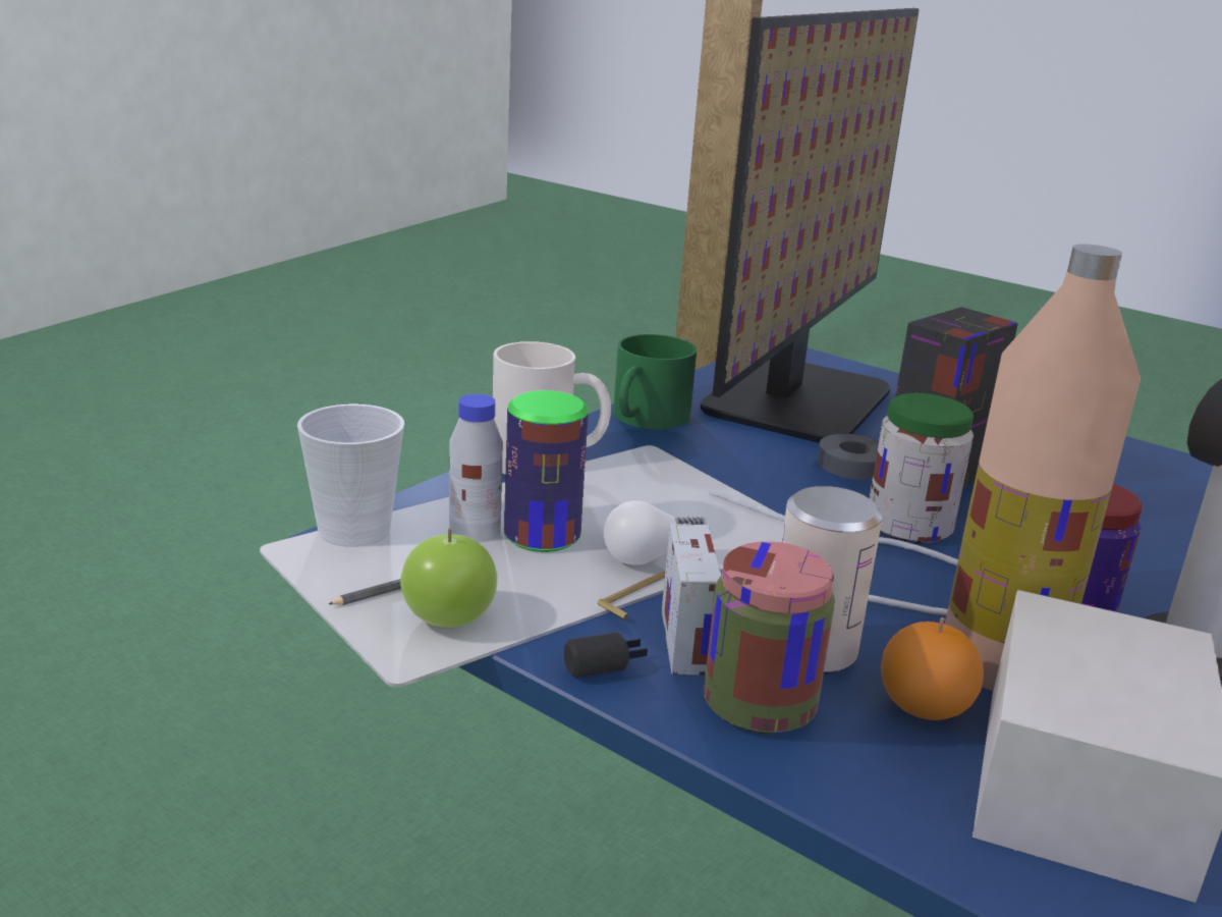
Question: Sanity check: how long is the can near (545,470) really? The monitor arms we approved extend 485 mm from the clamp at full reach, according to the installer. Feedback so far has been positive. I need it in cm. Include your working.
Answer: Distance ≈ 95.4 cm
Opposite edges: (542, 551), (548, 391)
Size in pixels = √((548 - 542)² + (551 - 391)²) = 160 px
Focal length ≈ 1160 px
Physical size = distance × size in pixels / focal length = 95.4 × 160 / 1160 = 13.2 cm
